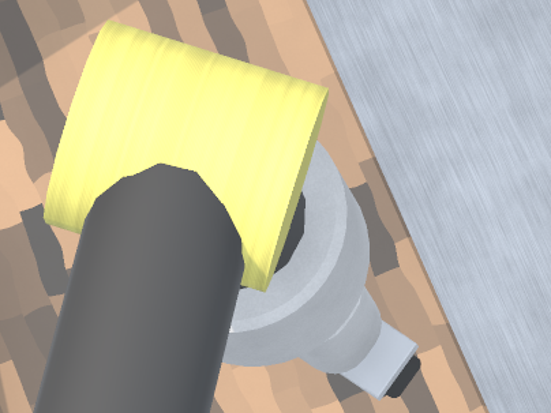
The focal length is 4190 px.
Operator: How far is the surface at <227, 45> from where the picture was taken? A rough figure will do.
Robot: 67 inches
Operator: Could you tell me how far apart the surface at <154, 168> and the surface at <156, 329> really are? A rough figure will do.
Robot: 2 inches
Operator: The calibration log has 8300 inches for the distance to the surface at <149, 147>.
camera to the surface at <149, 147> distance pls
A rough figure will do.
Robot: That 8300 inches doesn't fit this picture. I'd estimate 48 inches.
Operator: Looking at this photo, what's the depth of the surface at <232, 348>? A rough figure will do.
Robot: 52 inches
